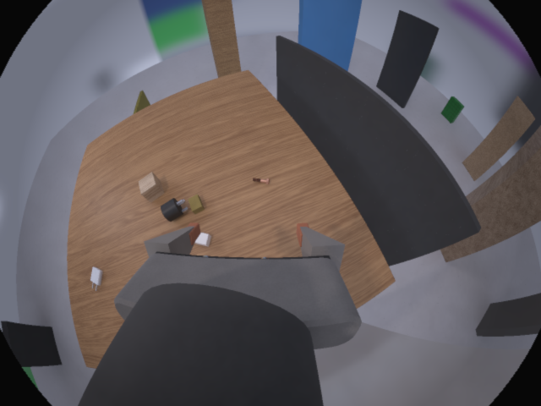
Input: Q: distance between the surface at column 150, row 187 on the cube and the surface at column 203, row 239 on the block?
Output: 18.3 cm
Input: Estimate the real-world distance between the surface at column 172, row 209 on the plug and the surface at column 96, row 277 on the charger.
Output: 30.4 cm
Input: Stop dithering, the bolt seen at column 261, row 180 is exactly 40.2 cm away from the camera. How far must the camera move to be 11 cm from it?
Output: 29.2 cm
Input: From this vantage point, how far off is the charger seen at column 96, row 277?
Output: 29.7 cm
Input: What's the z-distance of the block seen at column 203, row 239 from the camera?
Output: 34 cm
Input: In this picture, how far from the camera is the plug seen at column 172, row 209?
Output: 34.6 cm
